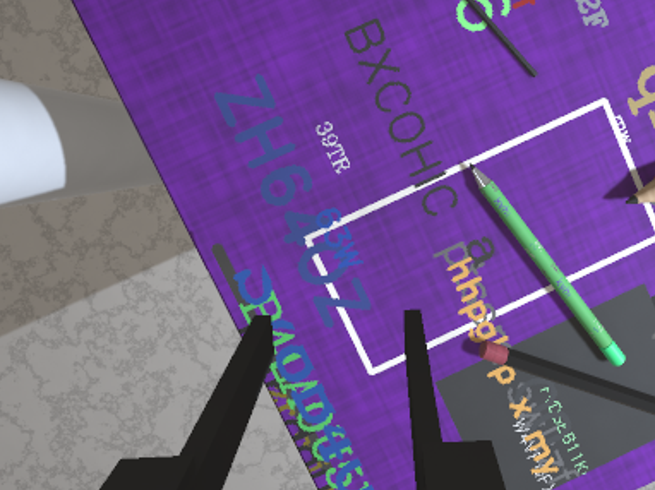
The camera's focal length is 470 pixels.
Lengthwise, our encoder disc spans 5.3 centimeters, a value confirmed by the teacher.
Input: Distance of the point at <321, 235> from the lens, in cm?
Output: The camera is 27.1 centimeters from the point at <321, 235>.
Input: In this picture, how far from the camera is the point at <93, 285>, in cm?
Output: 112.2 centimeters from the camera.
